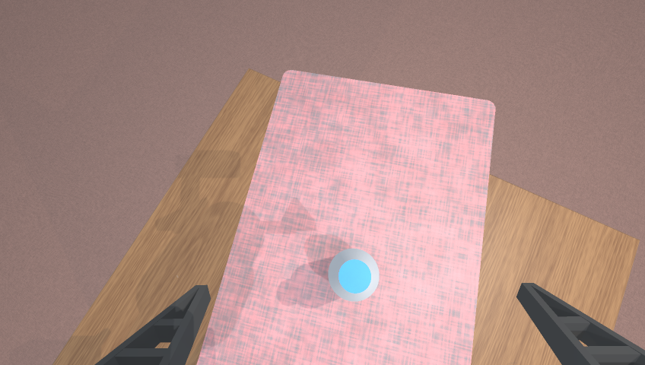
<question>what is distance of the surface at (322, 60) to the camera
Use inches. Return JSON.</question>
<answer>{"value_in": 55.2}</answer>
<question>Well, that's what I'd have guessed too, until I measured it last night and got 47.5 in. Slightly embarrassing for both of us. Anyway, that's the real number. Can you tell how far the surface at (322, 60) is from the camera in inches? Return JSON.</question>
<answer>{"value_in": 47.5}</answer>
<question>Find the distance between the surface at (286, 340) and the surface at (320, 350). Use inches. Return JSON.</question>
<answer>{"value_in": 1.7}</answer>
